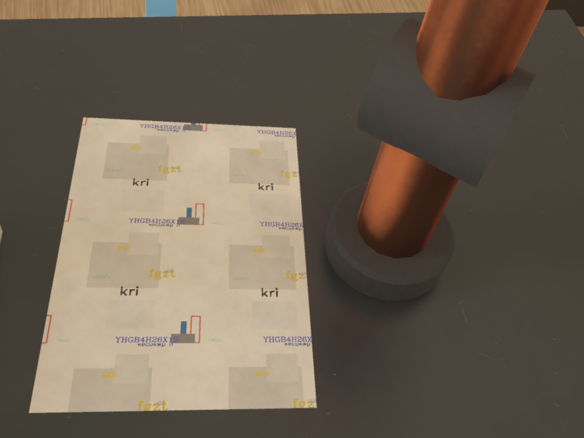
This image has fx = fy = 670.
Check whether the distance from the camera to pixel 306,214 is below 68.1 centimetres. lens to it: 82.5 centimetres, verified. no
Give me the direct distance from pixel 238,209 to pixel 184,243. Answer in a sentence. I get 8.2 centimetres.
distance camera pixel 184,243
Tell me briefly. Depth: 77.9 centimetres.
